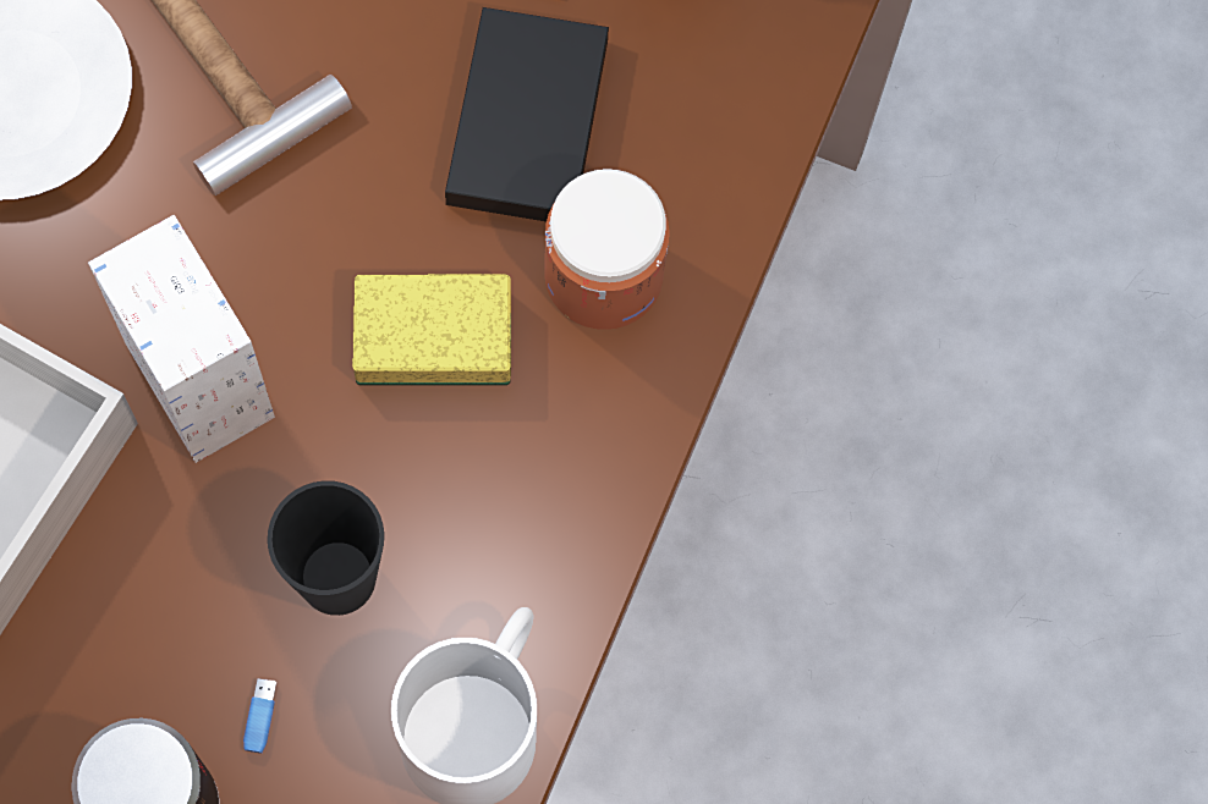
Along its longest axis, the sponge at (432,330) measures 0.1 metres.
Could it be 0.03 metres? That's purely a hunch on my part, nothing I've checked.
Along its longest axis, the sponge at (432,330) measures 0.1 metres.
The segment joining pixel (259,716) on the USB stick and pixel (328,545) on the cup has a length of 0.12 metres.
